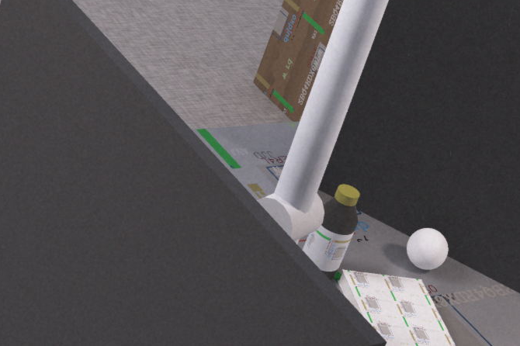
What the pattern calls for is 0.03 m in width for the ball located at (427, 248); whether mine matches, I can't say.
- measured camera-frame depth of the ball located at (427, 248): 2.12 m
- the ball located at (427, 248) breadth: 0.05 m
